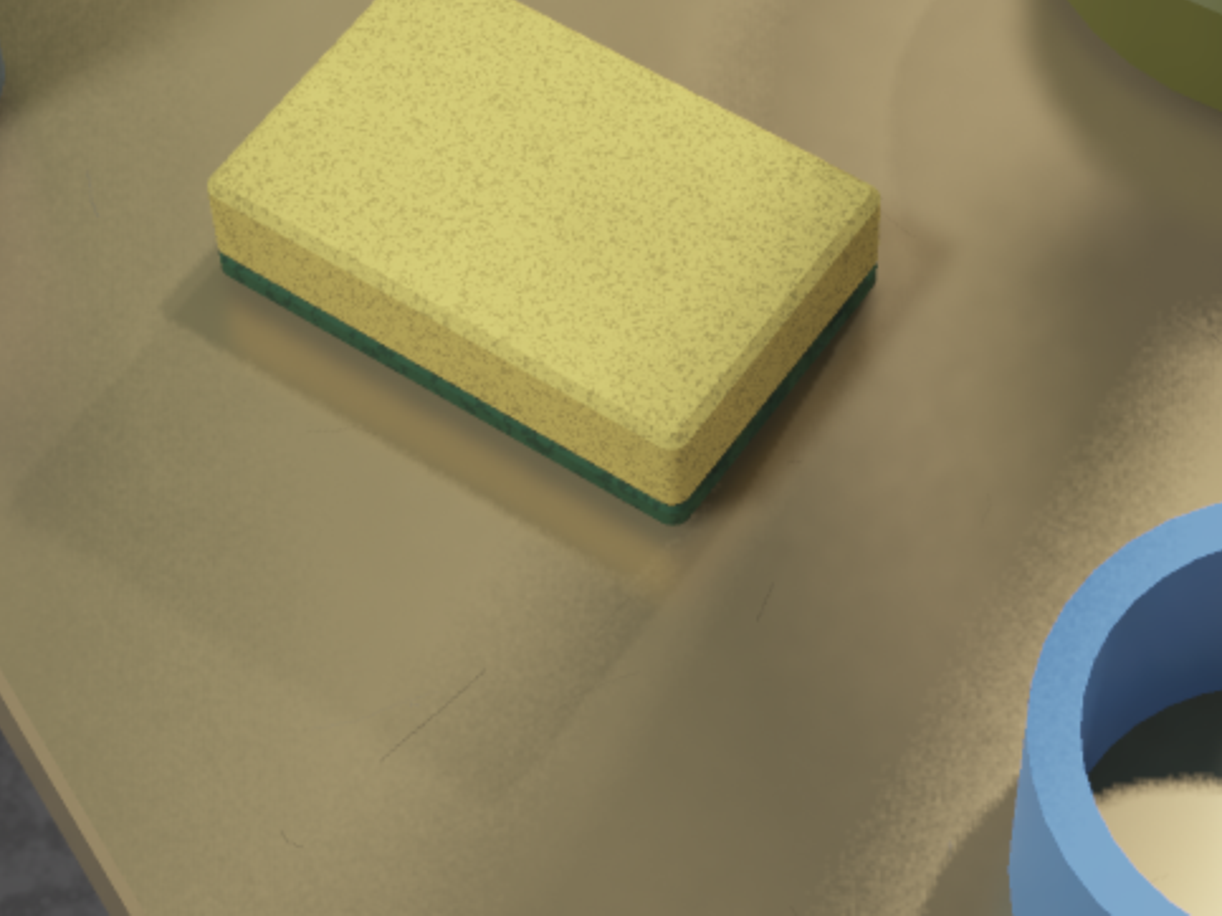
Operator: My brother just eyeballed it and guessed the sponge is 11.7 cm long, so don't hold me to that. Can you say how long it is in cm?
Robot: 10.8 cm
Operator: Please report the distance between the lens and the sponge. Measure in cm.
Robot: 69 cm
